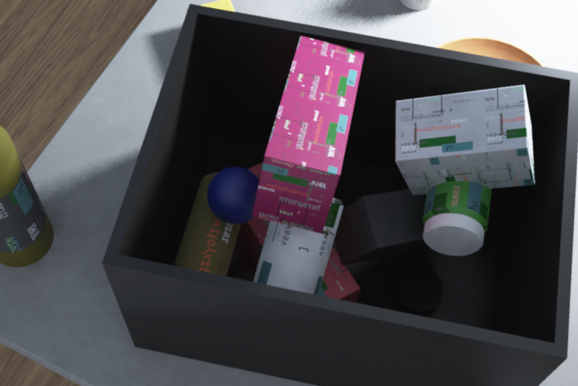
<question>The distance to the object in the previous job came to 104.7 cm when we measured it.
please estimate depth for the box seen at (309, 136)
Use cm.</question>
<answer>73.5 cm.</answer>
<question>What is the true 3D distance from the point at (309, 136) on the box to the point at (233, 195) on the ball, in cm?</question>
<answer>10.8 cm.</answer>
